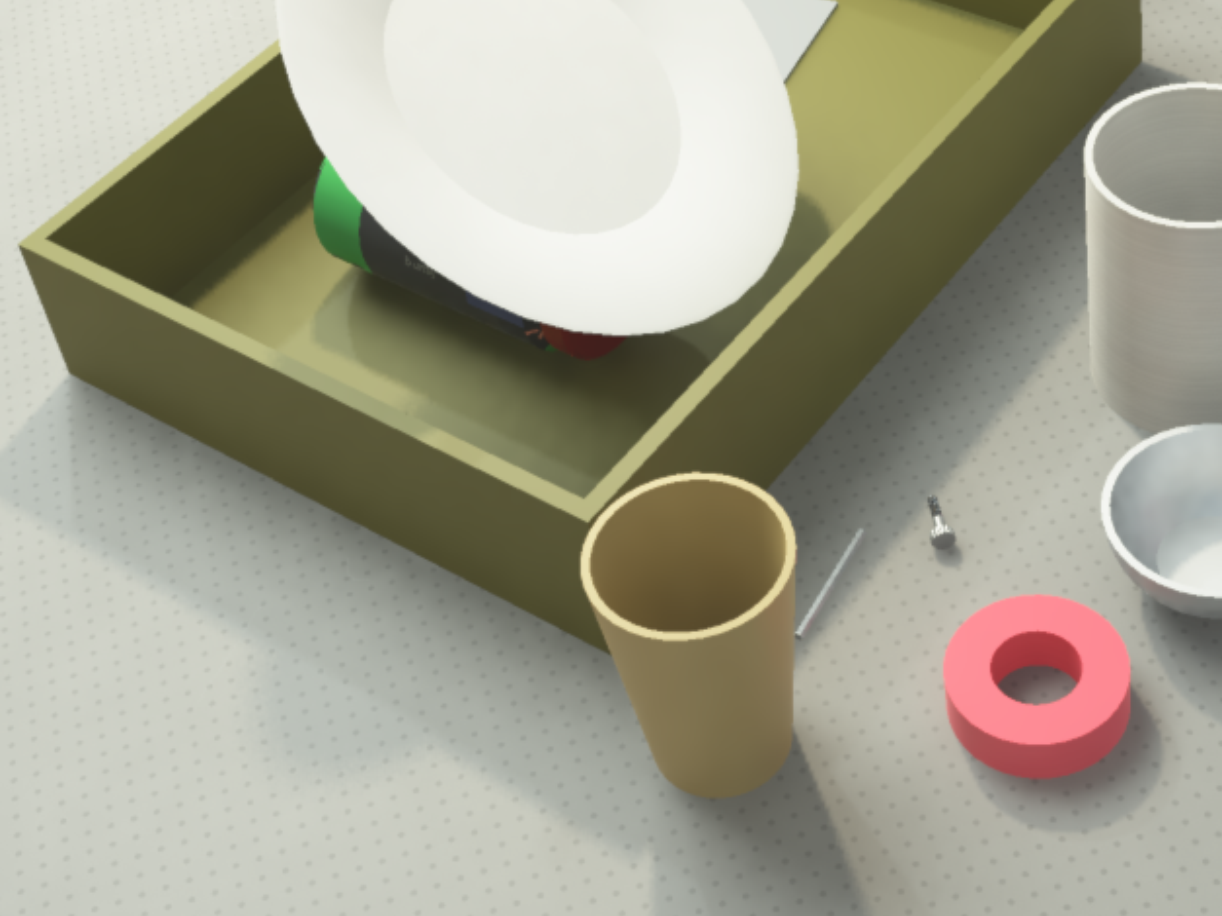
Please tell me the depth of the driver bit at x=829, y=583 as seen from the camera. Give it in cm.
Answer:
91 centimeters
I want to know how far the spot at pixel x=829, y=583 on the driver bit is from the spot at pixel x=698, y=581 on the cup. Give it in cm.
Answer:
7.5 centimeters
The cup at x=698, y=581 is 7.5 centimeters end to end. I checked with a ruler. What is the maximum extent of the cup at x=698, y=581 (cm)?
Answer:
7.5 centimeters
